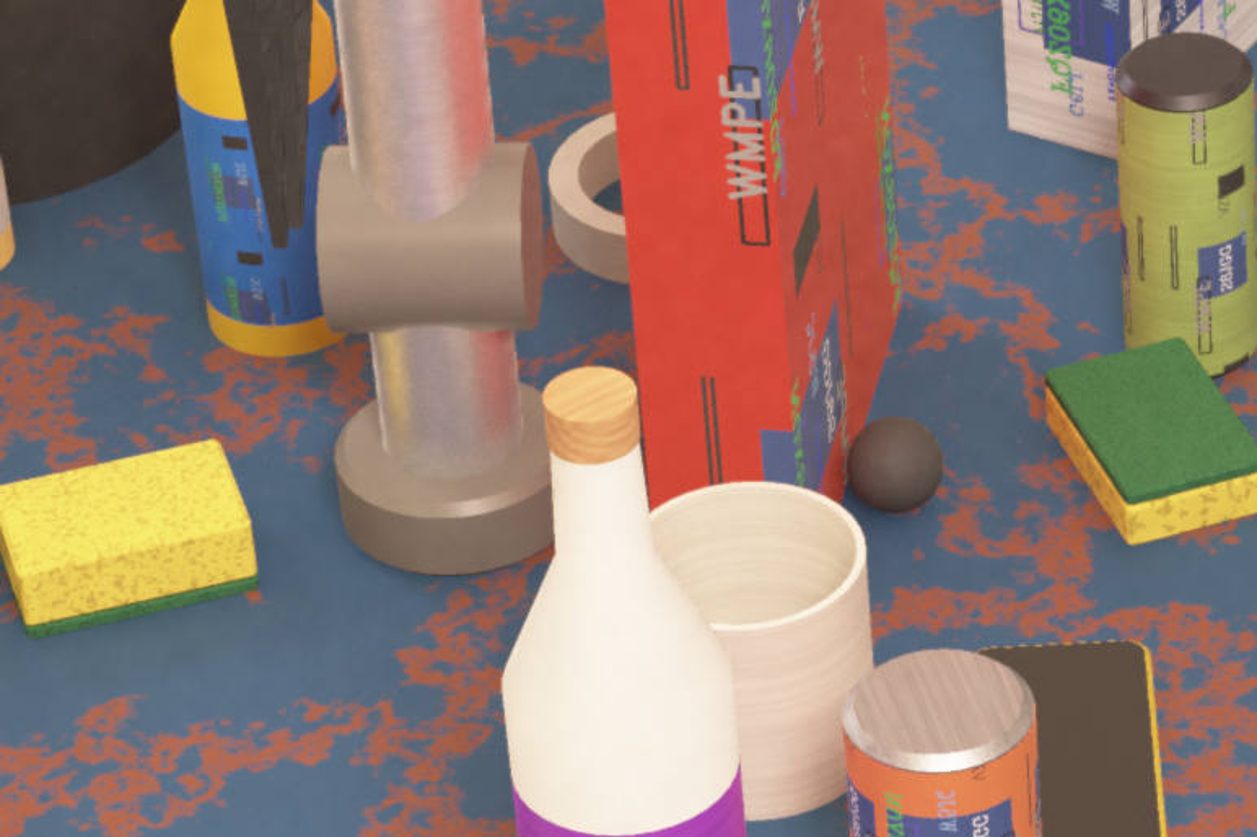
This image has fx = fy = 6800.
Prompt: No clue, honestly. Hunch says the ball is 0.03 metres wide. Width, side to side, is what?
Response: 0.04 metres

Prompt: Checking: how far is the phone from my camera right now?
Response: 2.47 metres

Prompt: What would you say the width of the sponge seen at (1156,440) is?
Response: 0.06 metres

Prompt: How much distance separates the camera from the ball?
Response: 2.59 metres

